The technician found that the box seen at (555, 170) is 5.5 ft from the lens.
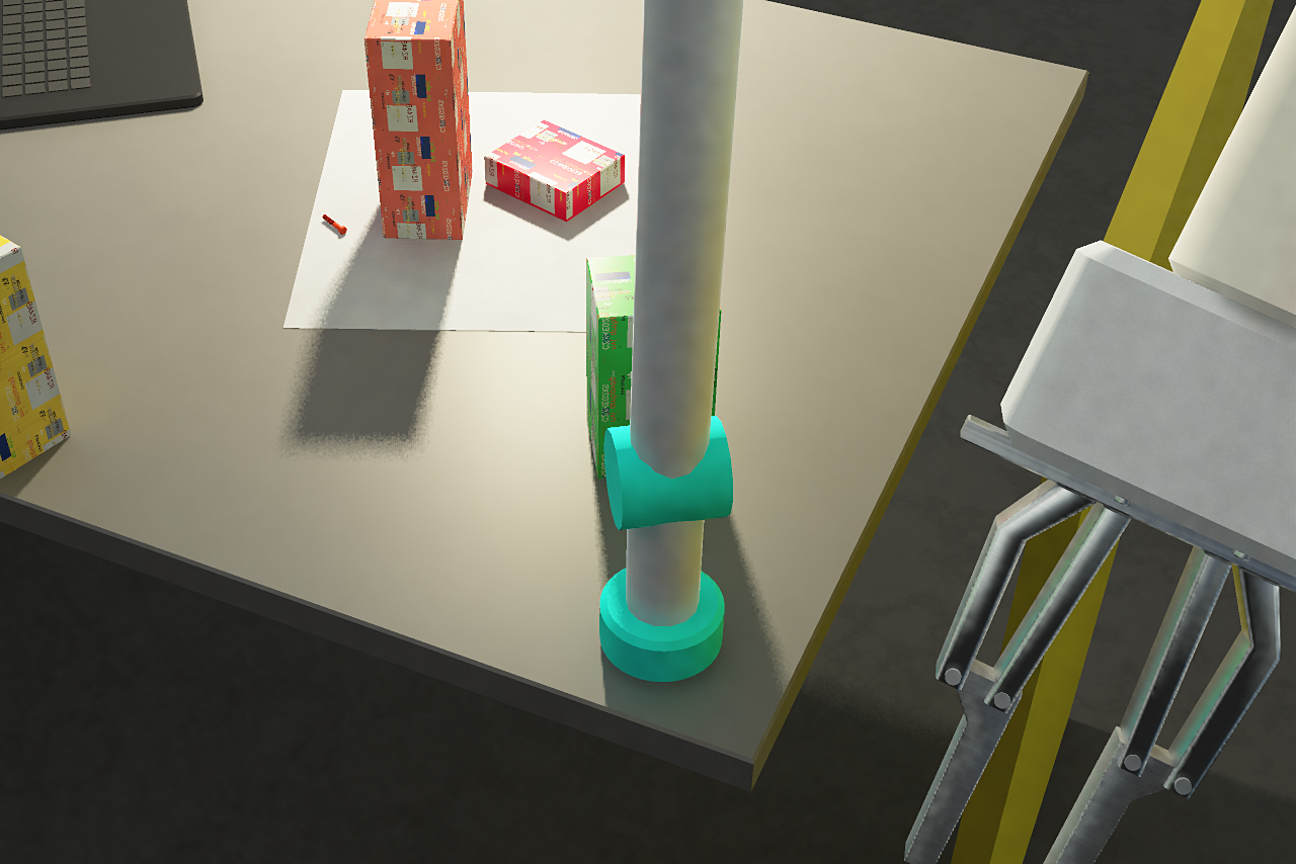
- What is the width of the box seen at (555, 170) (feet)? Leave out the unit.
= 0.4
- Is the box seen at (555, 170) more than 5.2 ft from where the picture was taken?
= Yep
